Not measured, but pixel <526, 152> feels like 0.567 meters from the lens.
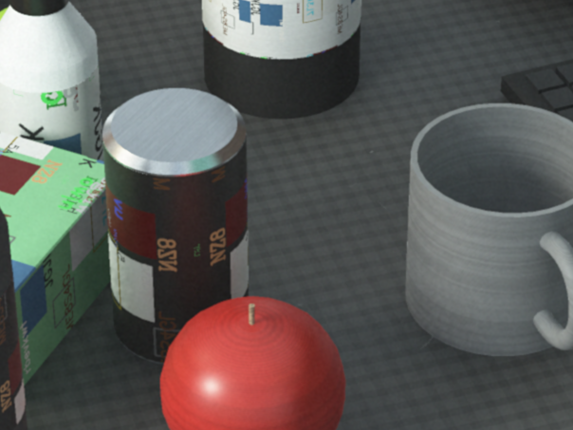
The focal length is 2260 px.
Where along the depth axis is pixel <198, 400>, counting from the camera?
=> 0.982 meters
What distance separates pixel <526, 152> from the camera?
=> 1.121 meters
